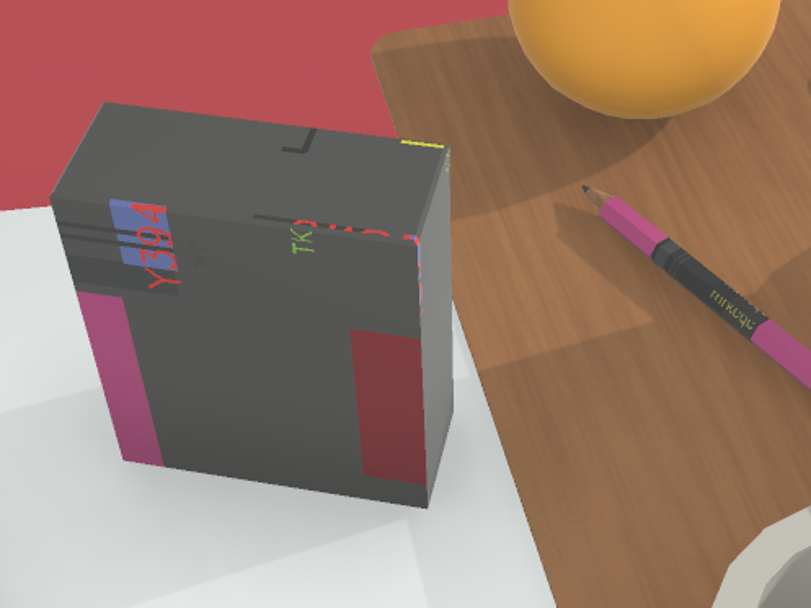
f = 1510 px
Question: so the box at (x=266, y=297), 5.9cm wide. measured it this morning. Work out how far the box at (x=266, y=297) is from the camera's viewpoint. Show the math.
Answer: Physical size = 5.9 cm, as given
Endpoints: (73, 281), (450, 328)
Size in the image = √((450 - 73)² + (328 - 281)²) = 380 px
Distance = focal length × physical size / size in the image = 1510 × 5.9 / 380 = 23.4 cm
